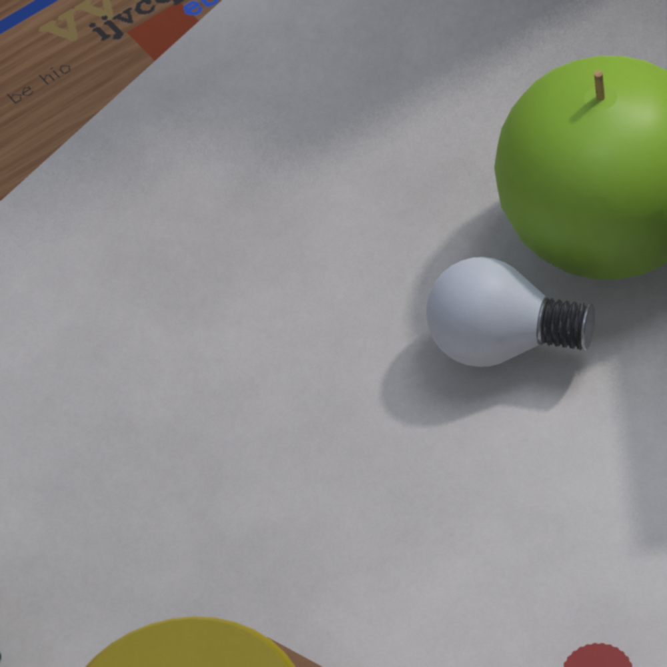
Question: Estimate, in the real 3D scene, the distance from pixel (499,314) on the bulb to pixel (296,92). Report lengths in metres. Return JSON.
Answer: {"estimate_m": 0.137}

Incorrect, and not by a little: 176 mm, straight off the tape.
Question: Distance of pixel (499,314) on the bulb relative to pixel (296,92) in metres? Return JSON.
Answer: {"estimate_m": 0.176}

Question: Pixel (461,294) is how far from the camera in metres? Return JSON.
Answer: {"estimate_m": 1.084}

